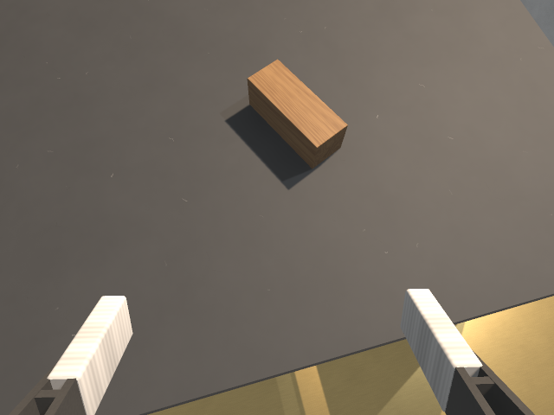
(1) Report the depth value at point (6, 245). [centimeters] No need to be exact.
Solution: 38 centimeters
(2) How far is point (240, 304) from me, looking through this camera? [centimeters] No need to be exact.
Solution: 36 centimeters
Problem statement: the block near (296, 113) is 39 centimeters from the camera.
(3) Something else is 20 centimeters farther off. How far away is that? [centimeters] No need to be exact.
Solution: 59 centimeters
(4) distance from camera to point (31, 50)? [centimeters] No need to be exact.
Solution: 48 centimeters
